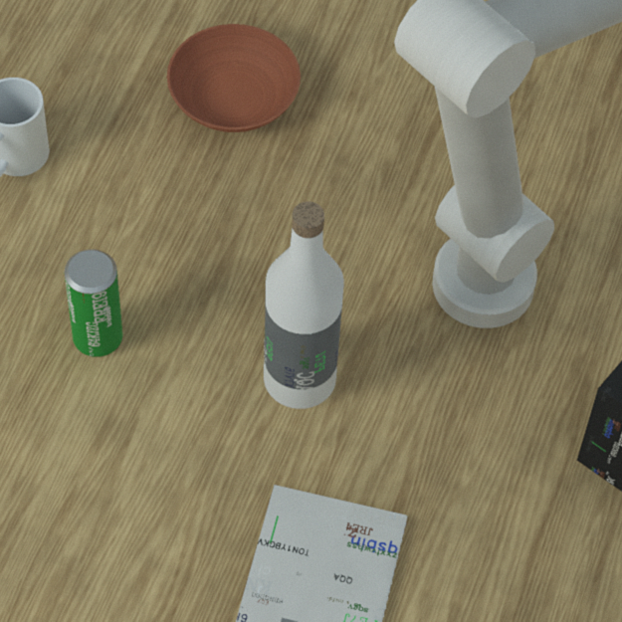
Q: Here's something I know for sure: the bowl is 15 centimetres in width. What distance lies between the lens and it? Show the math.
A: True size = 15.0 cm (as stated)
Endpoints: (167, 78), (300, 78)
Size in the image = 300 - 167 = 133 px
Focal length ≈ 2110 px
Depth = focal length × true size / size in the image = 2110 × 15.0 / 133 = 238.0 cm
